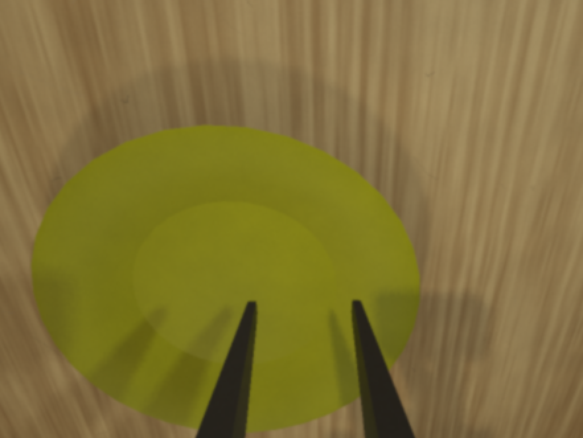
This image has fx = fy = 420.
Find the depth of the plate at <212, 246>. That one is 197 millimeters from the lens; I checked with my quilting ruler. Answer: 197 millimeters
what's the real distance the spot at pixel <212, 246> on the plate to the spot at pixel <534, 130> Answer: 151 millimeters
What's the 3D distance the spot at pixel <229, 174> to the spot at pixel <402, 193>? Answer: 77 millimeters
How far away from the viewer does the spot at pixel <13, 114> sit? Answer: 173 millimeters
